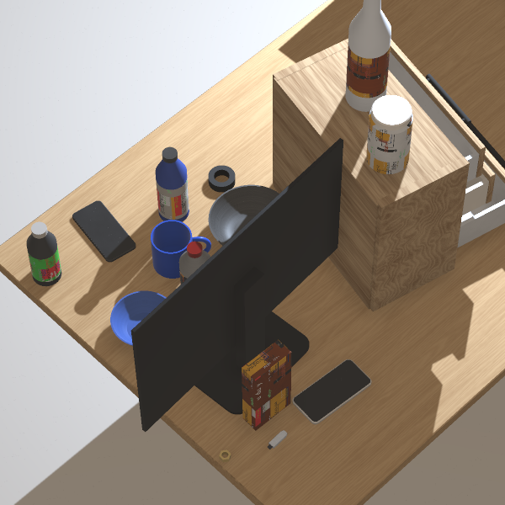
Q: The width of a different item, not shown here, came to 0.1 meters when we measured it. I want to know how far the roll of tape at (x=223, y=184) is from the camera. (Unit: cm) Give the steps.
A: Actual span ≈ 5.5 cm
Endpoints: (208, 178), (235, 178)
Apparent span = 235 − 208 = 27 px
Focal length ≈ 1850 px
Distance = focal length × actual span / apparent span = 1850 × 5.5 / 27 = 376.9 cm
